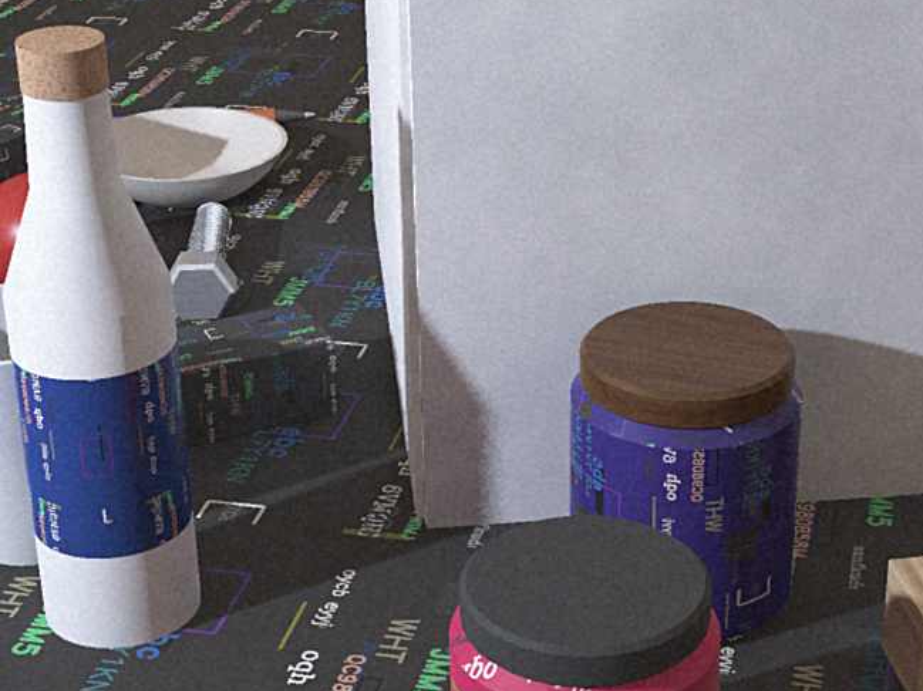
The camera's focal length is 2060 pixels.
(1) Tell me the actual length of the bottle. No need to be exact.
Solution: 9 inches
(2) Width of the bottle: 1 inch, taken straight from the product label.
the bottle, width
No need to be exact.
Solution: 1 inch
